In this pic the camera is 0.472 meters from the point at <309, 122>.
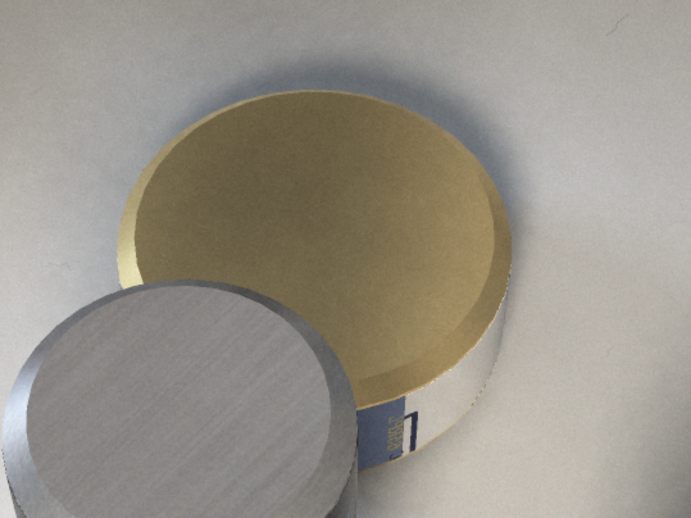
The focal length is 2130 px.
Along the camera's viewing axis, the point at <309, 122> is 0.472 meters out.
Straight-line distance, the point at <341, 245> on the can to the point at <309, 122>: 0.034 meters.
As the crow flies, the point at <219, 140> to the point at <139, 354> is 0.155 meters.
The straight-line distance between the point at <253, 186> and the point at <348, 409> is 0.151 meters.
